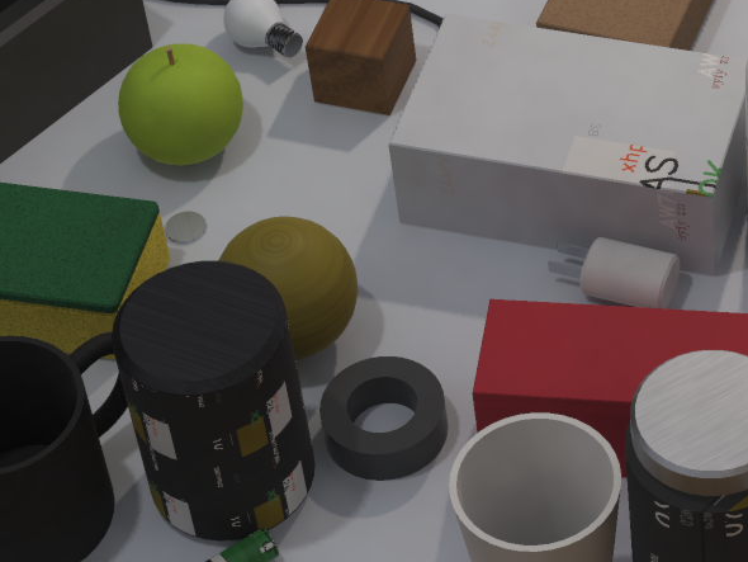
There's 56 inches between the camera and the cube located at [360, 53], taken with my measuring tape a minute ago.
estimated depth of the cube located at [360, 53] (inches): 56
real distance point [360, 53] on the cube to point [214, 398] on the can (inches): 10.8
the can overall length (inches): 4.9
